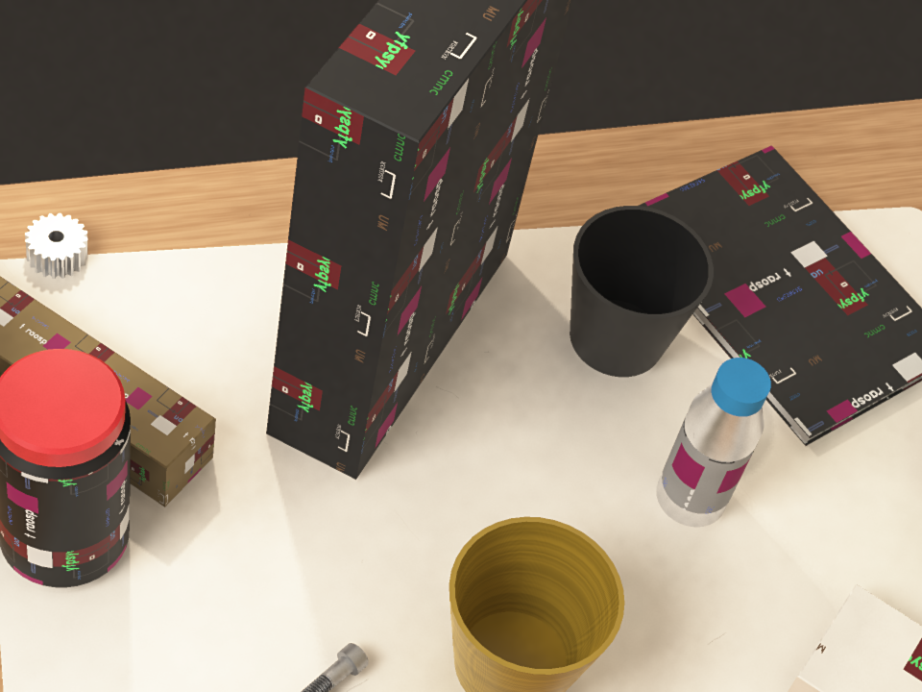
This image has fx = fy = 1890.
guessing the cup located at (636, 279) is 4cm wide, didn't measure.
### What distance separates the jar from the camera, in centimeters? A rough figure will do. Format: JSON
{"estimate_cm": 91}

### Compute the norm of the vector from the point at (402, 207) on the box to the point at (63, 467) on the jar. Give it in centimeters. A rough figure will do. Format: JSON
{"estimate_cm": 21}

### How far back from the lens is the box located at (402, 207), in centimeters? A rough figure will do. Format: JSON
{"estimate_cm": 88}

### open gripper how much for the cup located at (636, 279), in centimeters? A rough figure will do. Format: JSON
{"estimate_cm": 8}

